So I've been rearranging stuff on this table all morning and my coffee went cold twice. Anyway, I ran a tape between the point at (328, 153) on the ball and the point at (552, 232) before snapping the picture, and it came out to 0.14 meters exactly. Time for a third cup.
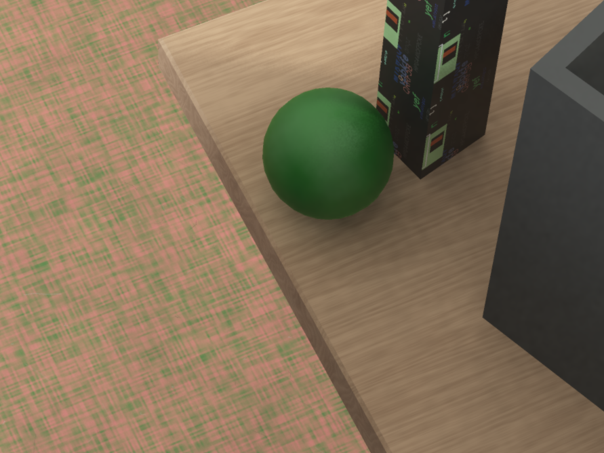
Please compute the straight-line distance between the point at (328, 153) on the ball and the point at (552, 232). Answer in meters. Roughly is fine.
0.14 meters
